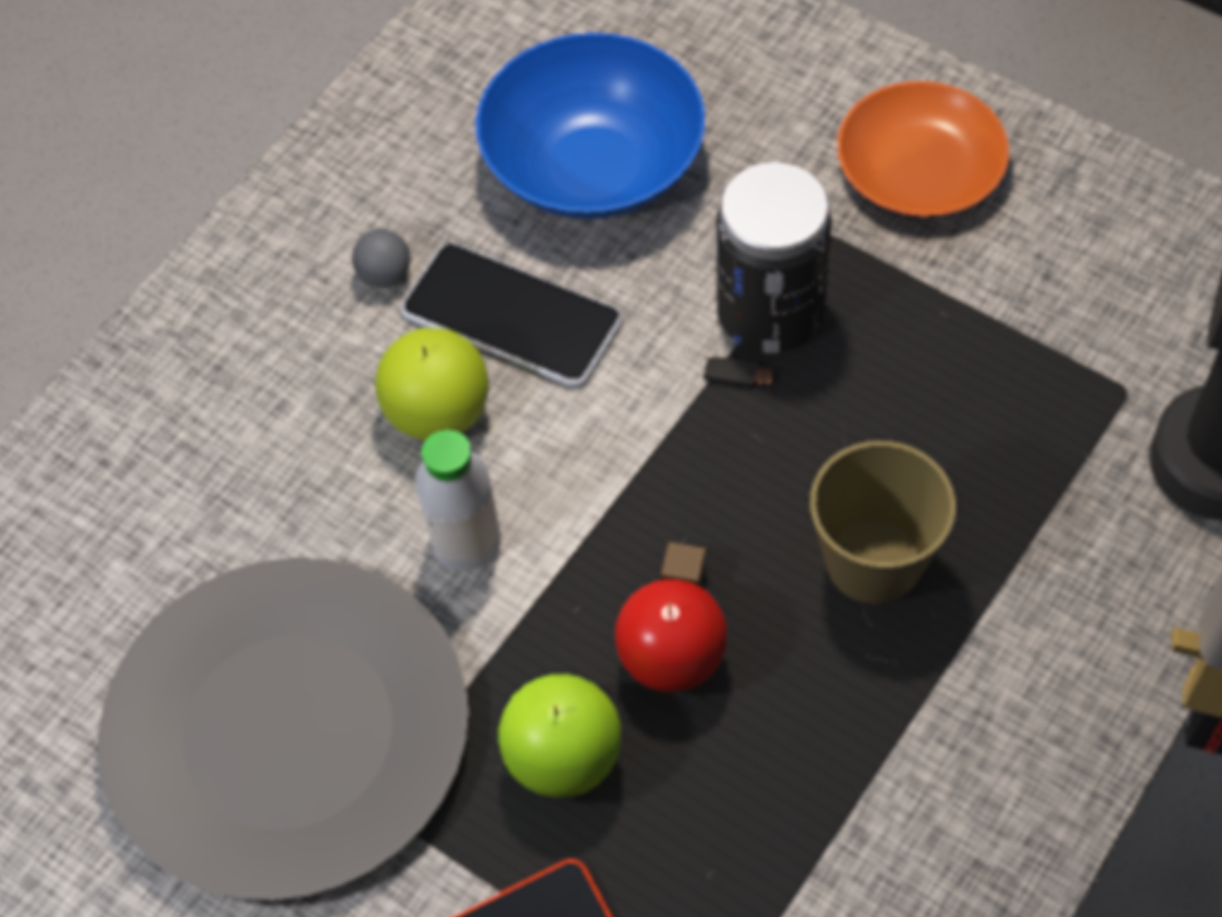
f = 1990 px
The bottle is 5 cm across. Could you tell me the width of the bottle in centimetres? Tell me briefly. 5 cm wide.
